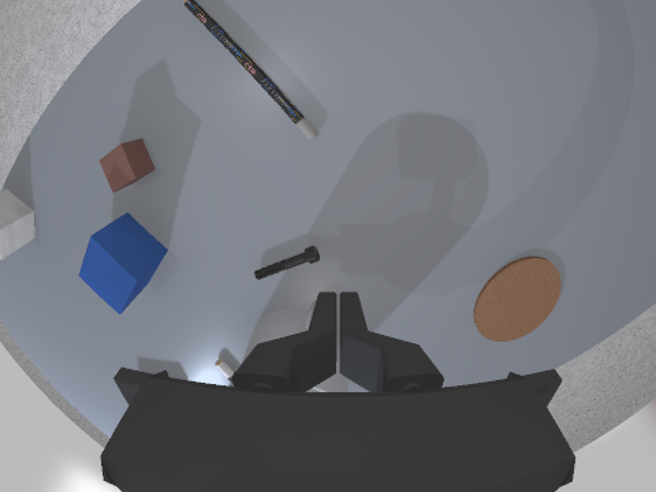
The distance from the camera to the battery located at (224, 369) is 28.1 cm.
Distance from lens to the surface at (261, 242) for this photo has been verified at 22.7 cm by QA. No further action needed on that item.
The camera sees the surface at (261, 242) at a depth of 22.7 cm.
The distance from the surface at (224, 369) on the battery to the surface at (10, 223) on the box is 28.6 cm.
